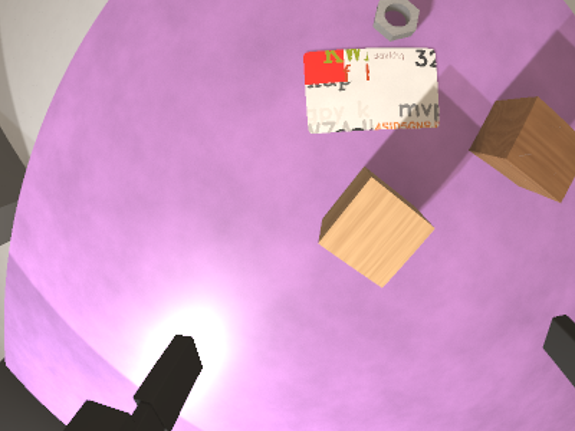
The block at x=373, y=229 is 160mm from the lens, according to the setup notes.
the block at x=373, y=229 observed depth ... 160mm.
